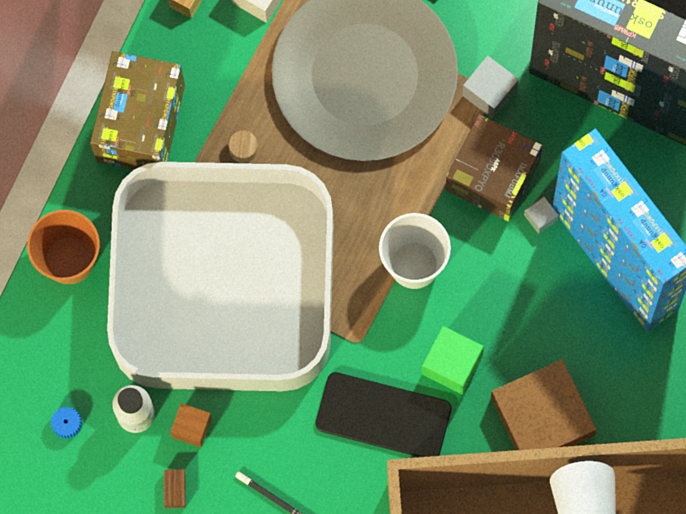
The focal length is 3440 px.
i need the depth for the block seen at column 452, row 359 4.21 m
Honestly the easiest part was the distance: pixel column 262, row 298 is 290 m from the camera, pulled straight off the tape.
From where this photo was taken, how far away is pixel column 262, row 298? 290 m can't be right. It looks like about 4.28 m.
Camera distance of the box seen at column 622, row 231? 4.02 m
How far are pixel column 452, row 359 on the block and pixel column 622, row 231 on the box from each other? 0.31 m
